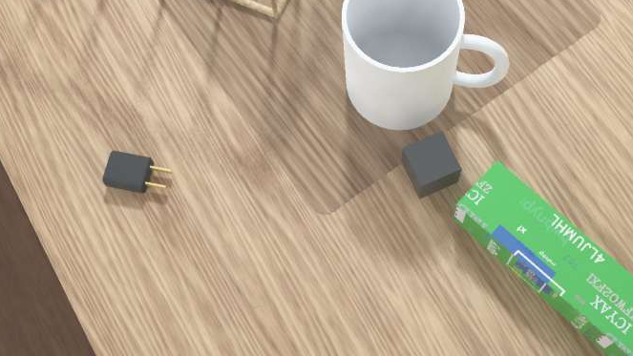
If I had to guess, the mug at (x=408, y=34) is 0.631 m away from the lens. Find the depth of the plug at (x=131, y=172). 0.701 m.
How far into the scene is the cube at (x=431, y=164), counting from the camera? 0.686 m.
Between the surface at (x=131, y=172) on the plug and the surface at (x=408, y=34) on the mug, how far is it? 0.235 m.
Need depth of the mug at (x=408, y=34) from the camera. 0.754 m.
